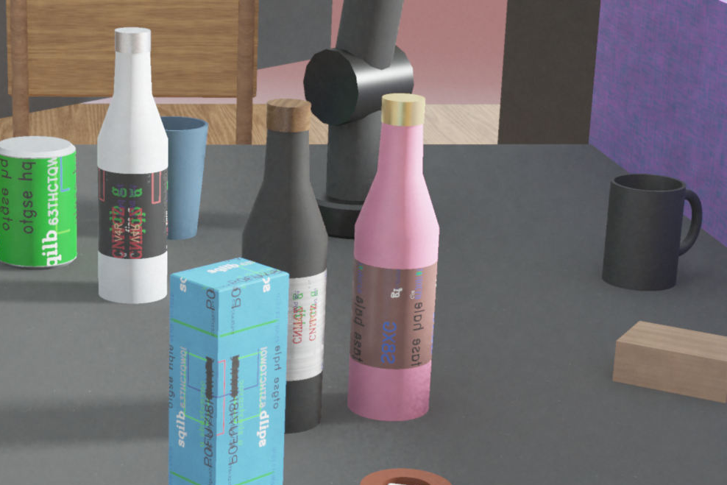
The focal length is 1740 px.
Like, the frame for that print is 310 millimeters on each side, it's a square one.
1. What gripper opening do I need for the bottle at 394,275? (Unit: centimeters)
5.8
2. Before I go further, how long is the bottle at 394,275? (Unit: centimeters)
23.5
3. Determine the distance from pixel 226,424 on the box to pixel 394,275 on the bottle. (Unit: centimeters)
29.8
